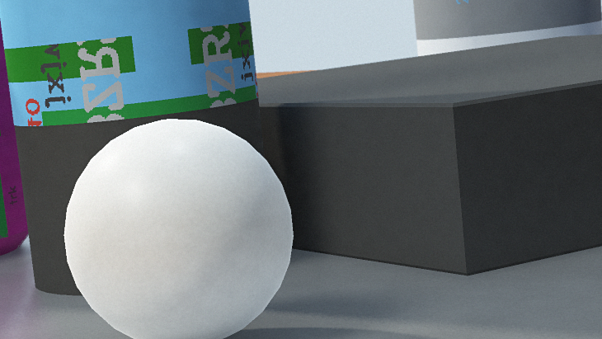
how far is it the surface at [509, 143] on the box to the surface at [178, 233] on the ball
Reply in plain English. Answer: Around 97 mm, point to point.
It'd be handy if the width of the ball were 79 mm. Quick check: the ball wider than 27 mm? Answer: yes
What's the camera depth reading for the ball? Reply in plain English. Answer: Maybe 268 mm.
